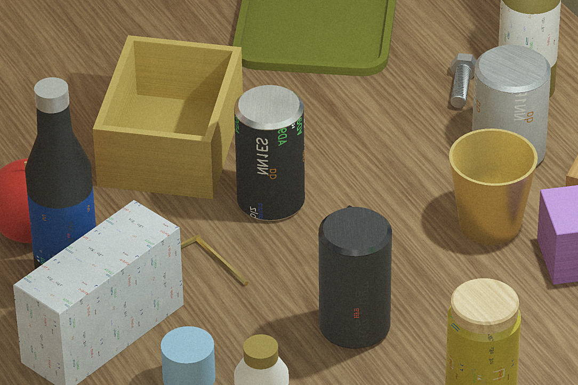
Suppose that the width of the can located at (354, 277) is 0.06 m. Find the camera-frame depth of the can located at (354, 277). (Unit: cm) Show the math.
Physical size = 6.0 cm, as given
Edge pixels: (319, 277), (391, 277)
Apparent size = 391 − 319 = 72 px
Focal length ≈ 2720 px
Distance = focal length × physical size / apparent size = 2720 × 6.0 / 72 = 226.7 cm
